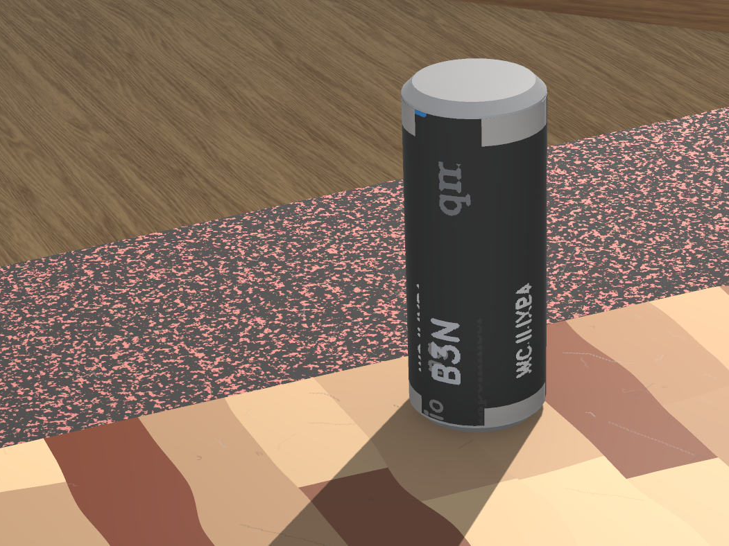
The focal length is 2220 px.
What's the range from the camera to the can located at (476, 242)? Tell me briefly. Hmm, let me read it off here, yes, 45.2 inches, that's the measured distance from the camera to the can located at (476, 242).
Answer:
It's 45.2 inches, as stated.
